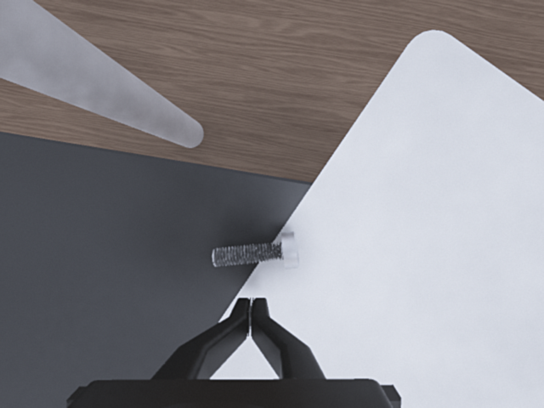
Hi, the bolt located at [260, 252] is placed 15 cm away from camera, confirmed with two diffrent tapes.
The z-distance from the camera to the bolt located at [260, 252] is 15 cm.
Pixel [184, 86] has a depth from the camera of 77.9 cm.
